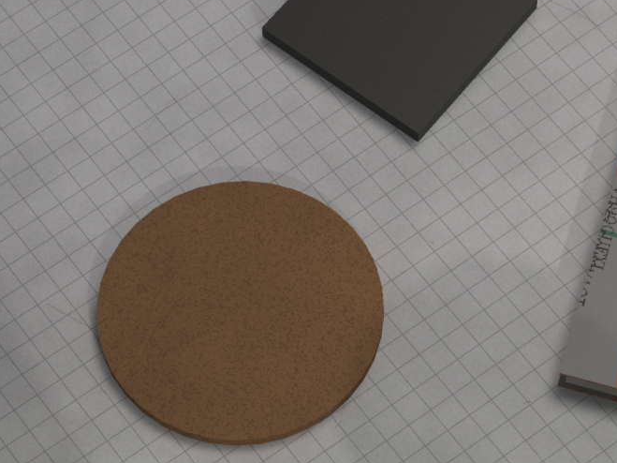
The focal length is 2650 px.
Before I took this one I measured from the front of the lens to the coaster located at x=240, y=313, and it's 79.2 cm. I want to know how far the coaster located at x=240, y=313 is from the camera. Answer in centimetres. It's 79.2 centimetres, as stated.
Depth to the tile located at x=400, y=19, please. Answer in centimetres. 83.6 centimetres.
